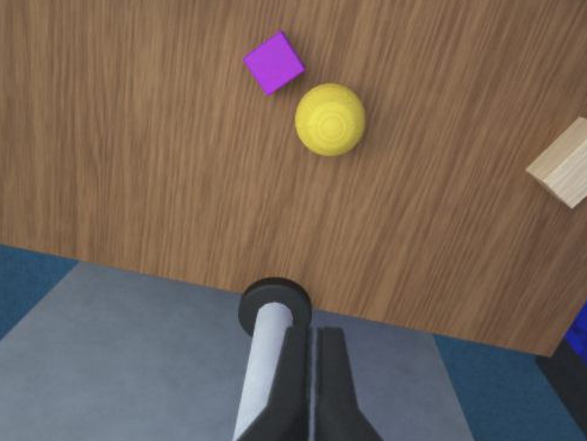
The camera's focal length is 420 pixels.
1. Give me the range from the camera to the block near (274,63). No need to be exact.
~0.38 meters
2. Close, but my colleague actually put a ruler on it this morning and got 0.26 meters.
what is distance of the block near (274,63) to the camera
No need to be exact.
0.26 meters
